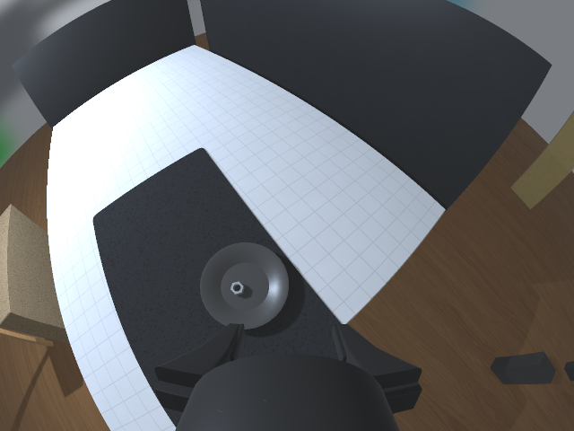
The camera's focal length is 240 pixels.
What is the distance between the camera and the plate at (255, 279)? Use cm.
Roughly 38.9 centimetres from the viewpoint.

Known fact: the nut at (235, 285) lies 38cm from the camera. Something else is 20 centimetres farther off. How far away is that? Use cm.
Going by the figure you gave, it's 58 centimetres.

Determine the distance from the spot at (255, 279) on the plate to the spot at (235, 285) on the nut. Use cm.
It comes to 3.4 centimetres.

